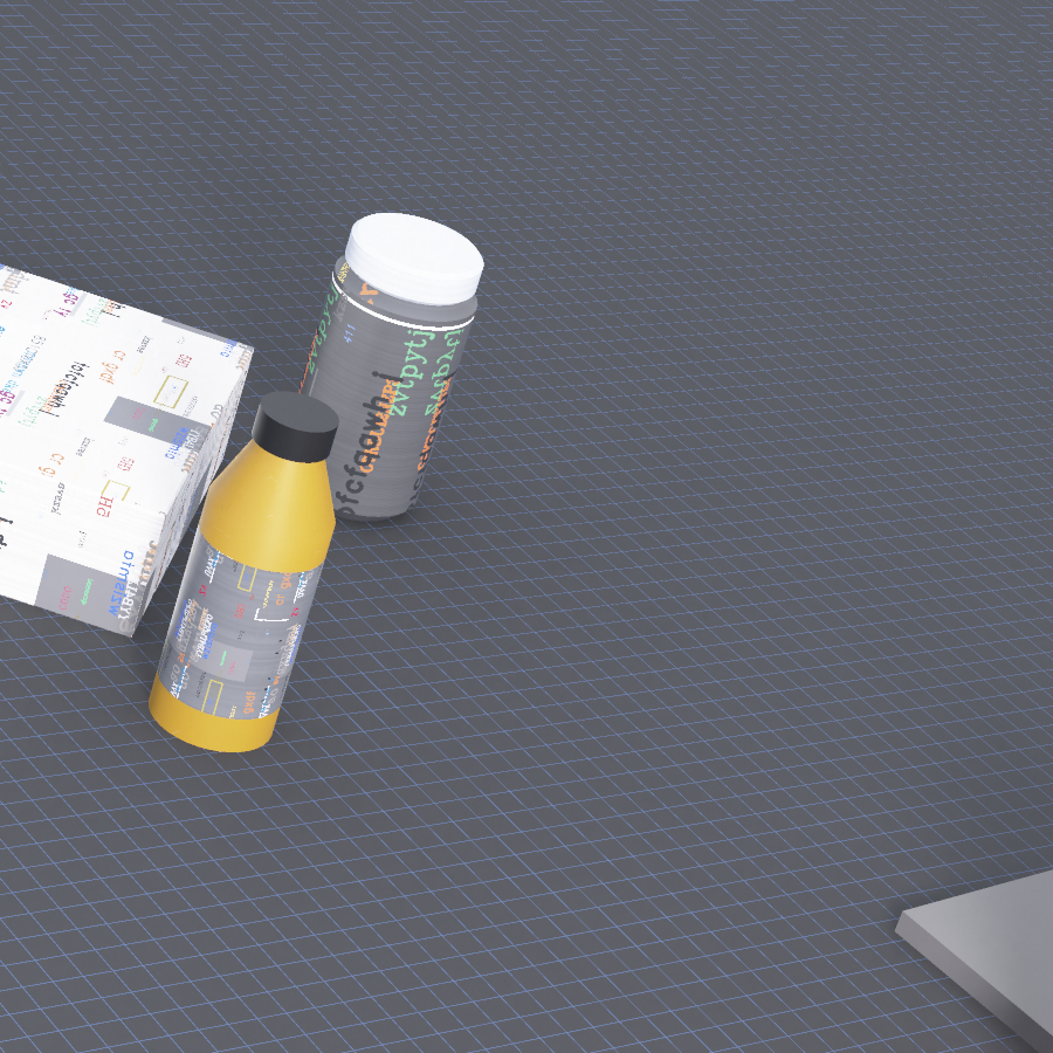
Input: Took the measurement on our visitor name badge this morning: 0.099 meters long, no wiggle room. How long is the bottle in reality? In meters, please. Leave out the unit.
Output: 0.14
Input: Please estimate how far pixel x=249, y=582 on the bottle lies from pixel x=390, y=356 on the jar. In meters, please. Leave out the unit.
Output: 0.21
